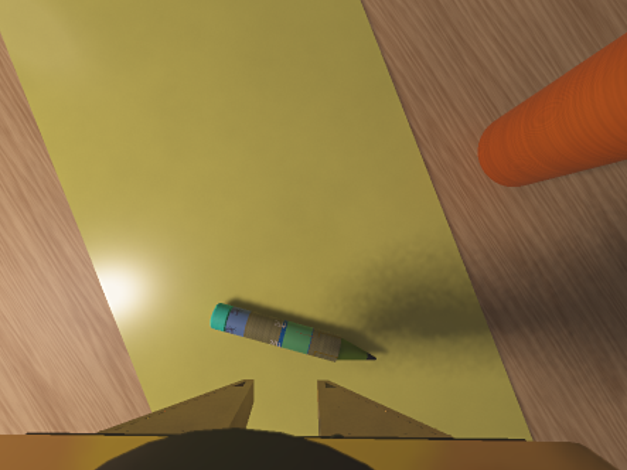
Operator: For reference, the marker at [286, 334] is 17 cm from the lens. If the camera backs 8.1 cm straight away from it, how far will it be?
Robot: 25.1 cm
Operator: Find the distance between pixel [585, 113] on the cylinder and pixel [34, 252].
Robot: 27.9 cm
